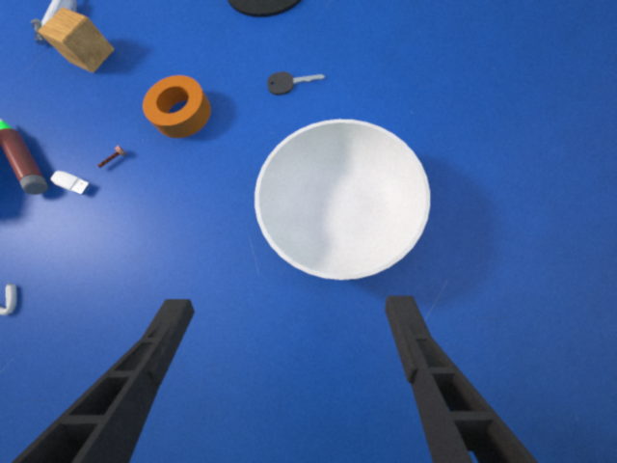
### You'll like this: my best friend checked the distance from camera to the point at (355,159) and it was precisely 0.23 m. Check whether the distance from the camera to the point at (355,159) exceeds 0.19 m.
yes

